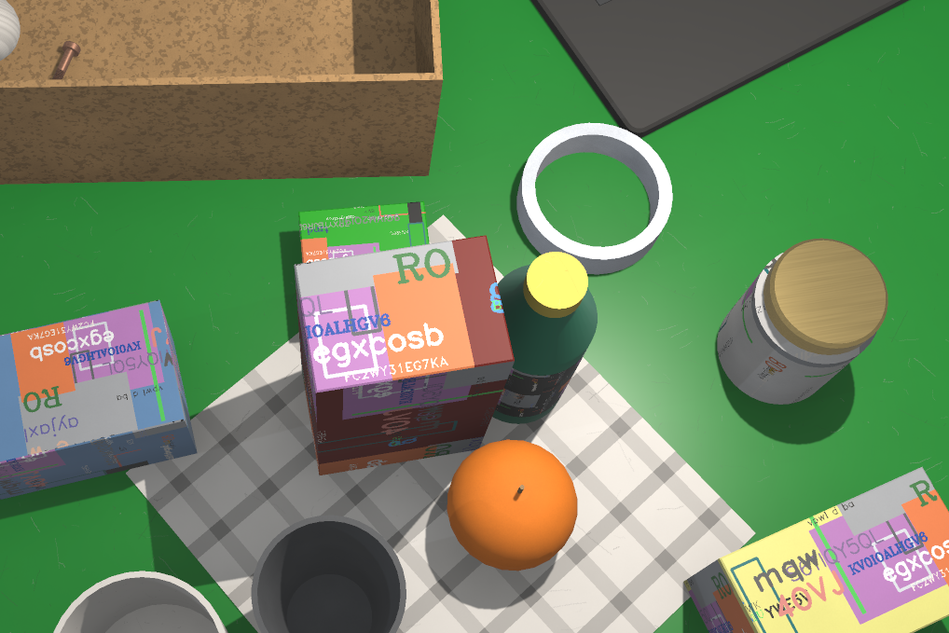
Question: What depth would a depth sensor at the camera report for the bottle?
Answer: 672 millimeters

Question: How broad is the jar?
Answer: 66 millimeters

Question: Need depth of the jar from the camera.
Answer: 707 millimeters

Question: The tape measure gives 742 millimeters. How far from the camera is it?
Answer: 742 millimeters

